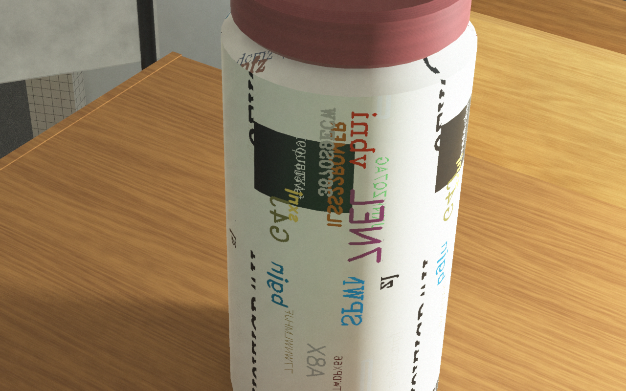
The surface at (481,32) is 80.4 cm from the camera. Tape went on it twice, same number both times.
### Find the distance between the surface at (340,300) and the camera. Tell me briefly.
The distance between the lens and the surface at (340,300) is 37.2 cm.

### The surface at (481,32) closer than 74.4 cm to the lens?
no

